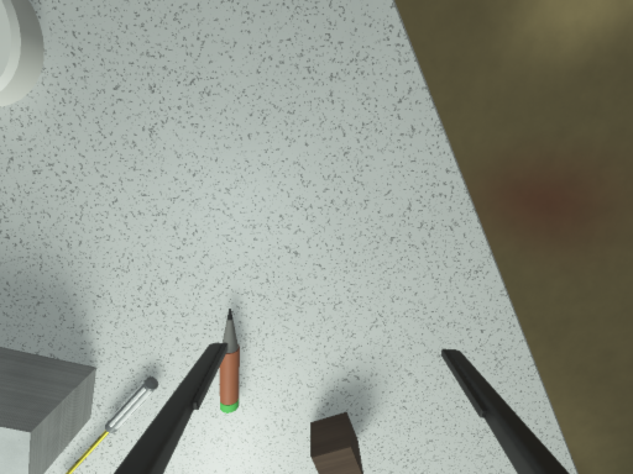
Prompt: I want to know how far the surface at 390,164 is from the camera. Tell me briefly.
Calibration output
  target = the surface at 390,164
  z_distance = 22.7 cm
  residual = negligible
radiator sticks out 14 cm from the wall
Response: The depth of the surface at 390,164 is 22.7 cm.

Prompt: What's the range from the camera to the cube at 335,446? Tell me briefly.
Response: The cube at 335,446 sits 25.3 cm from the camera.

